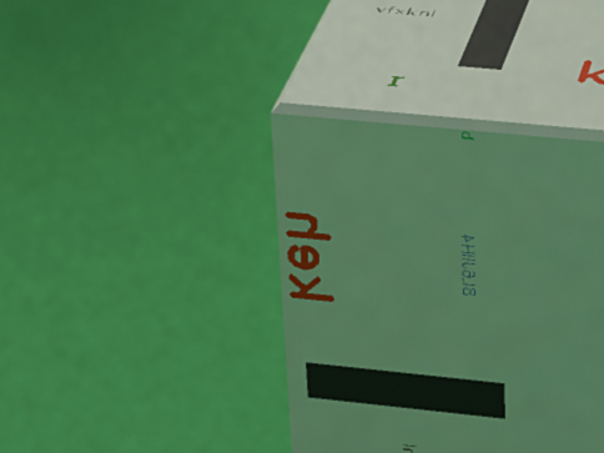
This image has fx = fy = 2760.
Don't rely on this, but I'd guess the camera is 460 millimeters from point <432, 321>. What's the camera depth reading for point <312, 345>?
About 276 millimeters.
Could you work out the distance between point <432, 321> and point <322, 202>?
16 millimeters or so.
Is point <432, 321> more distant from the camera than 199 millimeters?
yep
